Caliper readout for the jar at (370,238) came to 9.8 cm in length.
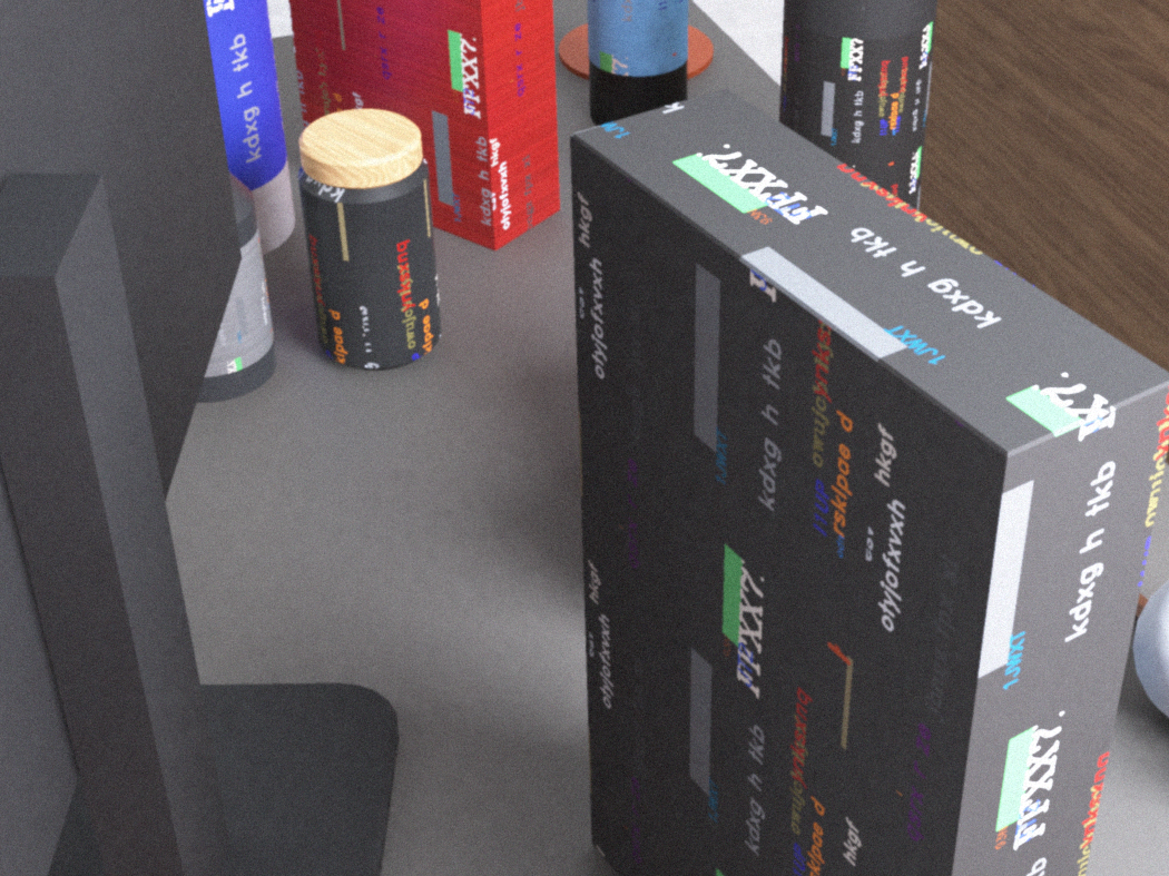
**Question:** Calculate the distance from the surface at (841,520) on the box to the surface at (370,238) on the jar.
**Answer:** 37 cm

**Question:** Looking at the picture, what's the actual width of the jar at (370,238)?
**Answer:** 4.6 cm

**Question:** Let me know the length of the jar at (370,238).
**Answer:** 9.8 cm

